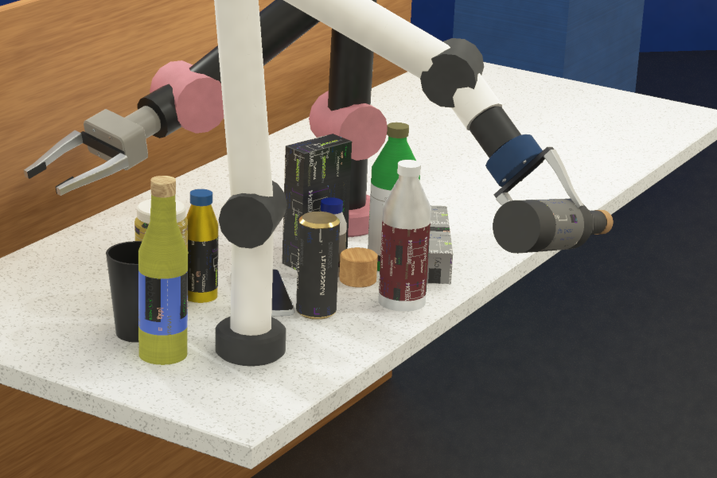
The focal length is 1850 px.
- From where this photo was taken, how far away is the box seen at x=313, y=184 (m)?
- Approximately 2.53m.
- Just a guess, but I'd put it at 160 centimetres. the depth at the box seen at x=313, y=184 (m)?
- Approximately 2.53m.
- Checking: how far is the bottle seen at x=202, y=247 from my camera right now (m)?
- Approximately 2.42m.
